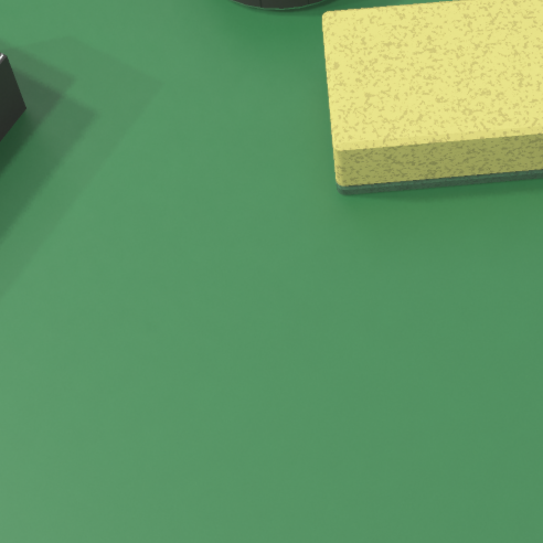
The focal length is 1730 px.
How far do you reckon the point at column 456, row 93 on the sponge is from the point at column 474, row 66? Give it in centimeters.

1.3

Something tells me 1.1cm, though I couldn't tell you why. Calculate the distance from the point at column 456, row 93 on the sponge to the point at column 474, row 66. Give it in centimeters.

1.3

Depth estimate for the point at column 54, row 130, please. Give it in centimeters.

67

